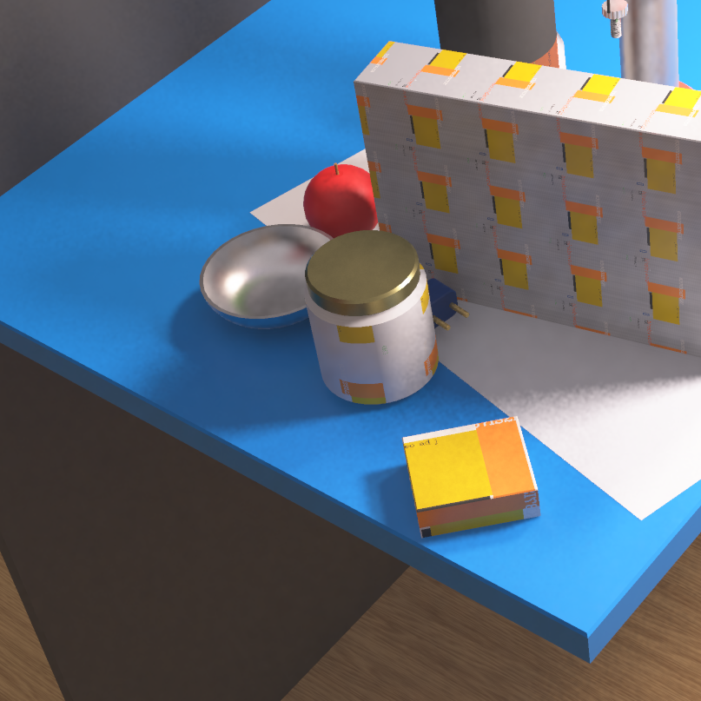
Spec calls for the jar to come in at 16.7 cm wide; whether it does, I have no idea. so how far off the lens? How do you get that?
Real span ≈ 8.5 cm
Opposite edges: (311, 329), (430, 305)
Span in the image = √((430 - 311)² + (329 - 305)²) = 121 px
Focal length ≈ 1670 px
Distance from the camera = focal length · real span / span in the image = 1670 · 8.5 / 121 = 117.3 cm
